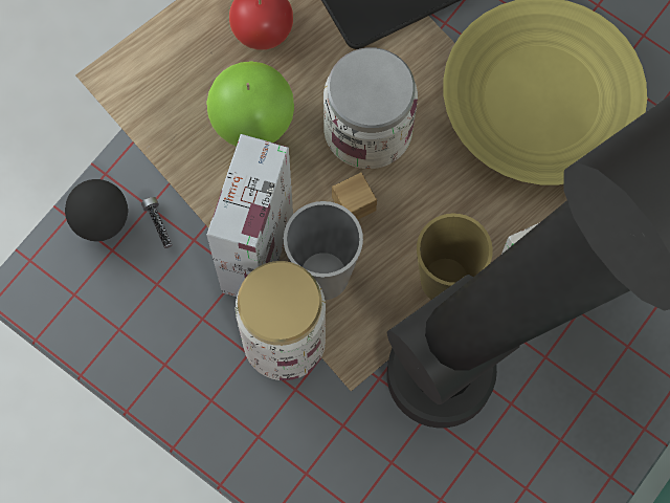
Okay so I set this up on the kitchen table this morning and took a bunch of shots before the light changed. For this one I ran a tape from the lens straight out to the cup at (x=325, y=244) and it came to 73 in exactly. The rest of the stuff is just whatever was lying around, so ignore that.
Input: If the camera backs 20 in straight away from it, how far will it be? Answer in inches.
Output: 93 in.
